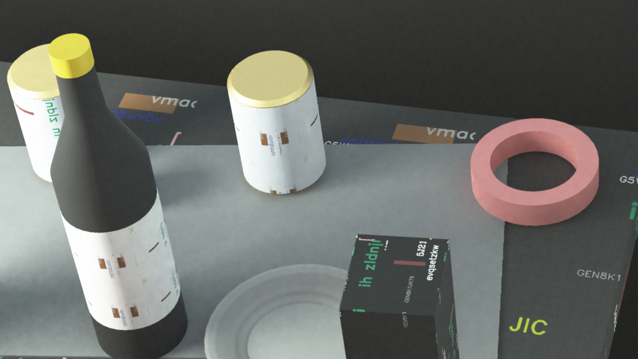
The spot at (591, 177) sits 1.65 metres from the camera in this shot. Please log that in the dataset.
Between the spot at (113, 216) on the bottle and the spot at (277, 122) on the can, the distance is 0.24 metres.
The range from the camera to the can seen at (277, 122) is 1.65 metres.
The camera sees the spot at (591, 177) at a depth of 1.65 metres.
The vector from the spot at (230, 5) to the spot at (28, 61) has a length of 0.47 metres.
